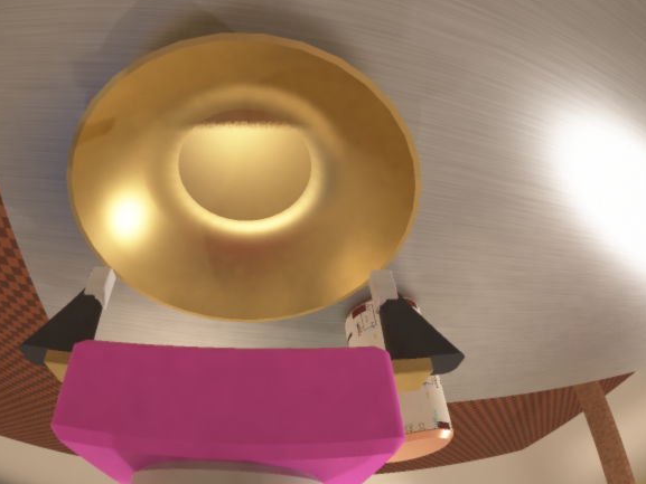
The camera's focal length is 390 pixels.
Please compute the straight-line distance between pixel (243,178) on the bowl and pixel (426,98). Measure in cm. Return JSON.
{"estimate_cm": 11.2}
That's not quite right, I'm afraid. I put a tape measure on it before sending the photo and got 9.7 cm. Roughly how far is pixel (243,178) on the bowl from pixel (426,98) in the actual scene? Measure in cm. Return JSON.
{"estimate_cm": 9.7}
